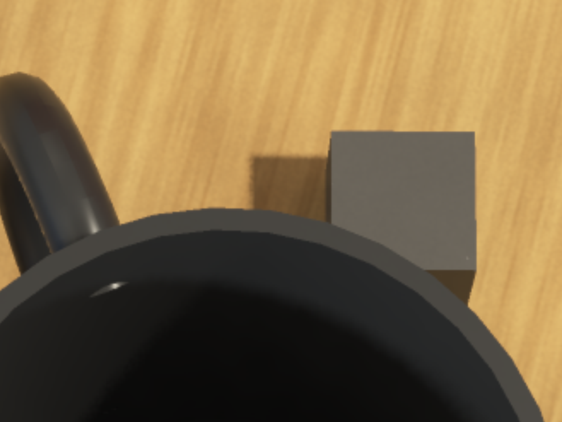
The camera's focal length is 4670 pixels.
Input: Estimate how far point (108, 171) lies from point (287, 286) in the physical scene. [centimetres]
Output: Approx. 9.3 cm
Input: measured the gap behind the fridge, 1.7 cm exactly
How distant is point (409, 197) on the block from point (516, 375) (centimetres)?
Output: Approx. 9.5 cm
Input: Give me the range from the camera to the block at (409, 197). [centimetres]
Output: Approx. 68.5 cm
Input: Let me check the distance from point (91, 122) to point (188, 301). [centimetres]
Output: Approx. 8.6 cm
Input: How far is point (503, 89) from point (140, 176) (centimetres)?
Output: Approx. 5.7 cm
